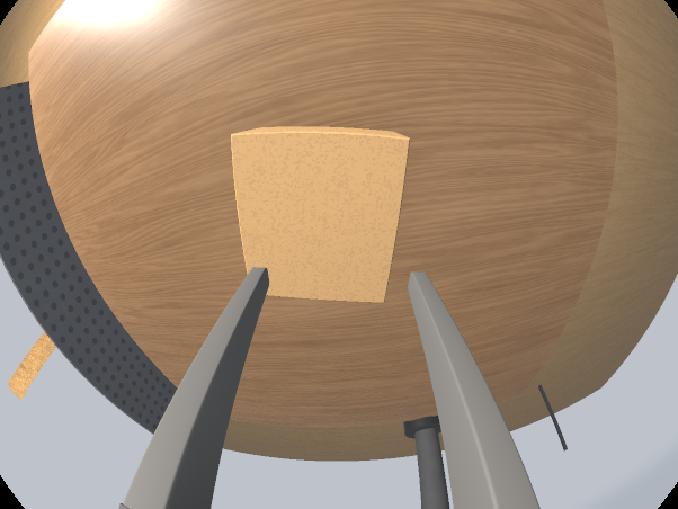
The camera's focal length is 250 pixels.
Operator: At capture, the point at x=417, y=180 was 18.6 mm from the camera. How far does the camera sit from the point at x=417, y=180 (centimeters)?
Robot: It looks closer to 18.6 cm, so I'd double-check that 18.6 mm.
